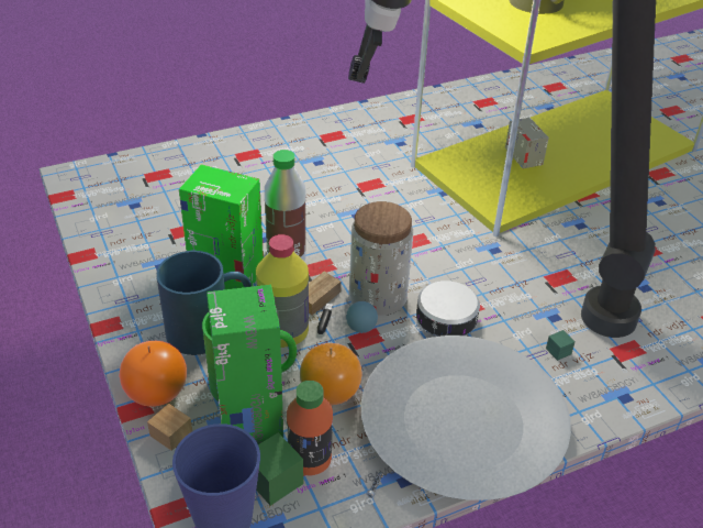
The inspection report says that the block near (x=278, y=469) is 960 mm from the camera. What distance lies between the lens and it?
960 mm from the camera.

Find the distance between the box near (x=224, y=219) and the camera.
Depth: 1154 mm.

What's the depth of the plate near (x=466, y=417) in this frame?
Depth: 1077 mm.

